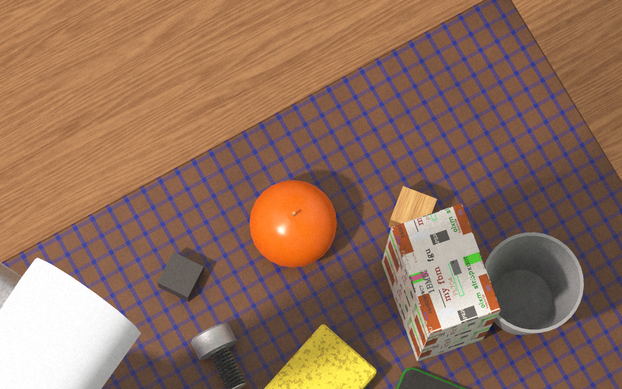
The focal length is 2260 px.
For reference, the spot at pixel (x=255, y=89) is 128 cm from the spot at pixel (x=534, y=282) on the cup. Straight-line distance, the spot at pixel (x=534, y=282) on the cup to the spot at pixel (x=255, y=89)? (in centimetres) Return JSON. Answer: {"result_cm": 128}
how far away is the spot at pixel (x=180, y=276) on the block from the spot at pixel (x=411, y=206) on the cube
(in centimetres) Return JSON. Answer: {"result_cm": 26}
